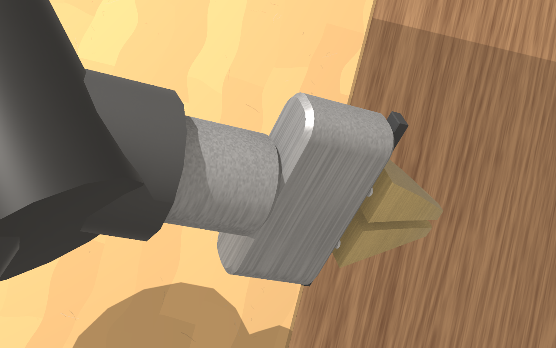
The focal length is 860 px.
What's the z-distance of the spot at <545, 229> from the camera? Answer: ~142.8 cm
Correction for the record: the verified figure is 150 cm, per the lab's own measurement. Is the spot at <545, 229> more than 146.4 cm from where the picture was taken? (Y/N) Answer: Y
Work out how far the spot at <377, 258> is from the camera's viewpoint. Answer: ~149 cm
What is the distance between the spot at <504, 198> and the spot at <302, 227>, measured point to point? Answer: ~115.4 cm
